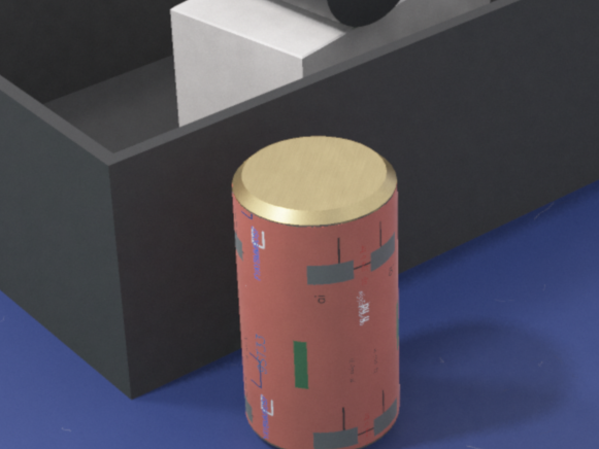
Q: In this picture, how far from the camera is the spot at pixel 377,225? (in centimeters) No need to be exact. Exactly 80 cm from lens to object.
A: 80 cm.
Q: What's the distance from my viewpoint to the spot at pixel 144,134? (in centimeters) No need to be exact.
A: ~108 cm.
